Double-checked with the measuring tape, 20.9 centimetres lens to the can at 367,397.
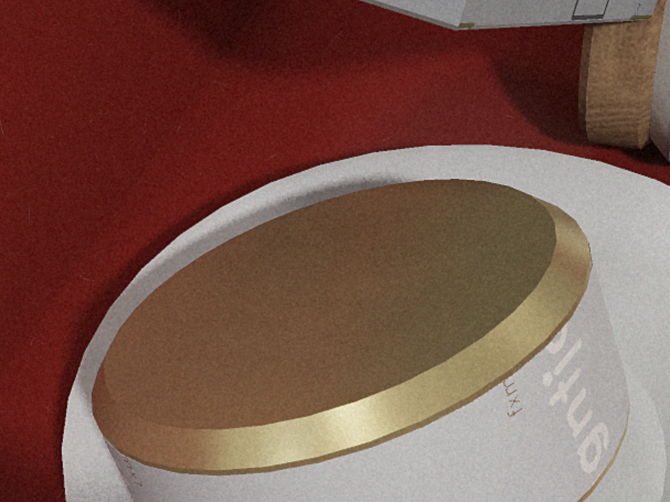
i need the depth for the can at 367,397 20.9 centimetres
